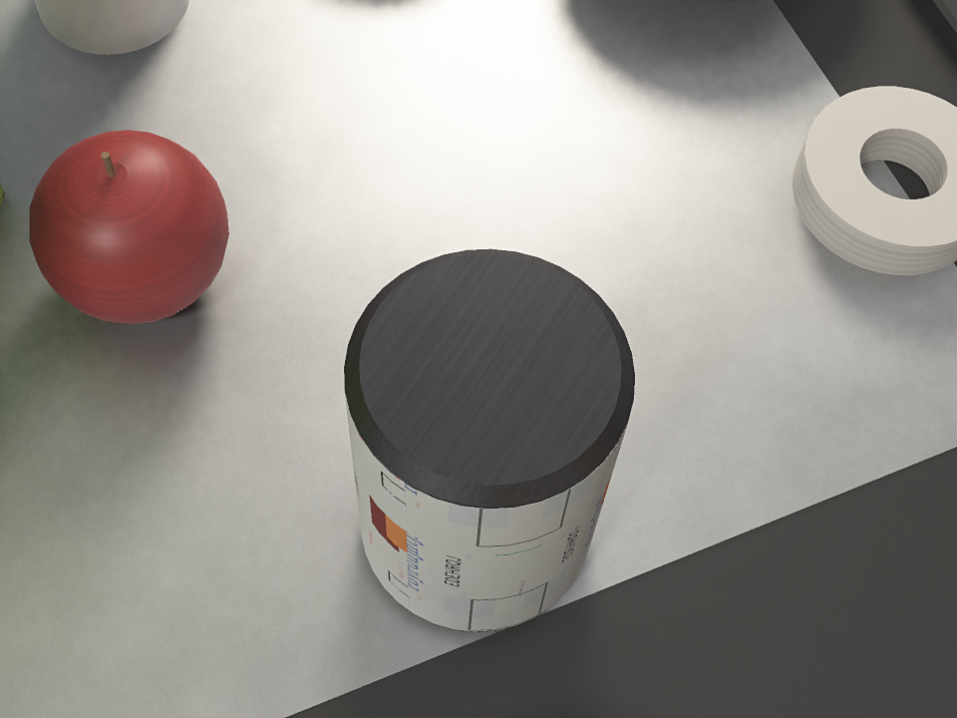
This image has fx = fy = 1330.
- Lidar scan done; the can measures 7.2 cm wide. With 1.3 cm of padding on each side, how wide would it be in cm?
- 9.8 cm
